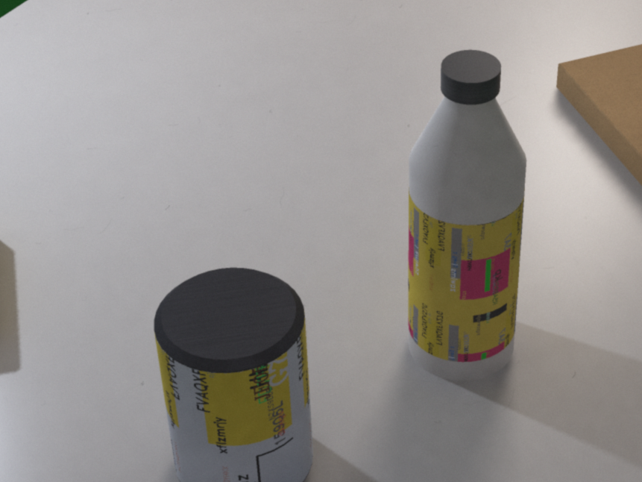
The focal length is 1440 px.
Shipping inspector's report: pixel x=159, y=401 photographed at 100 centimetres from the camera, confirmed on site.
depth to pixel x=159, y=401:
100 centimetres.
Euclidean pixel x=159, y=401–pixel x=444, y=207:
24.9 centimetres.
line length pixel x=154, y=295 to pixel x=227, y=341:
24.7 centimetres.
